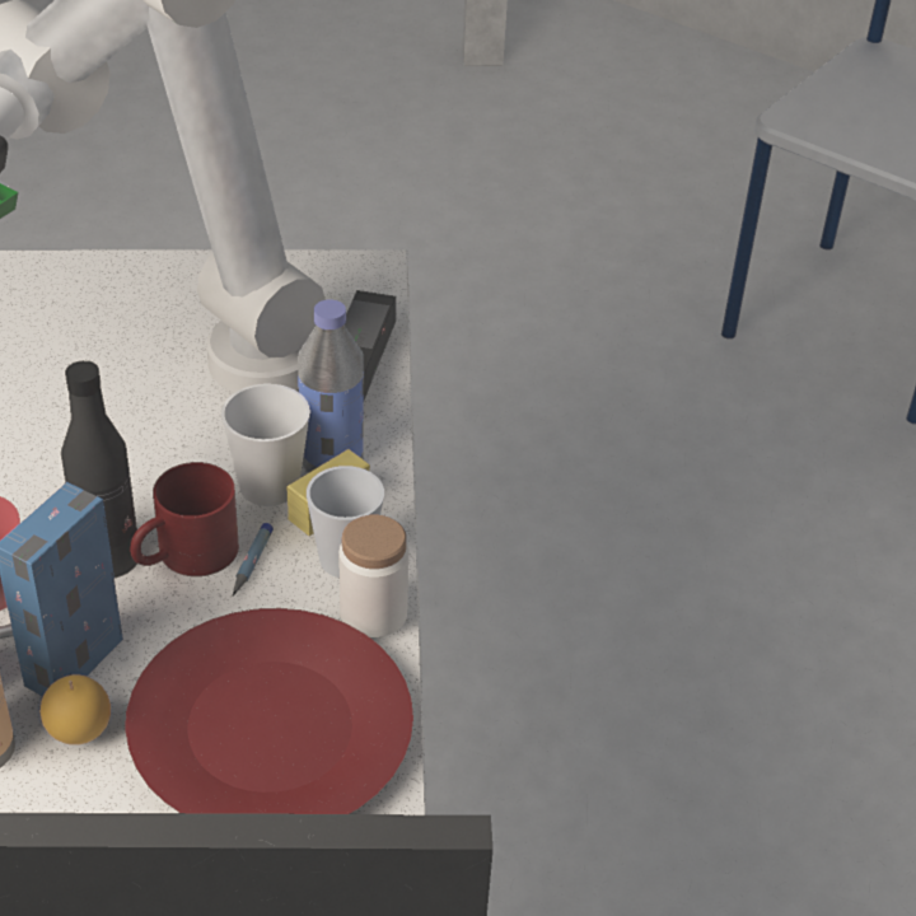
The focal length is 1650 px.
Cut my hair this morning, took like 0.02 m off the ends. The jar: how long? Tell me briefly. It's about 0.11 m long.
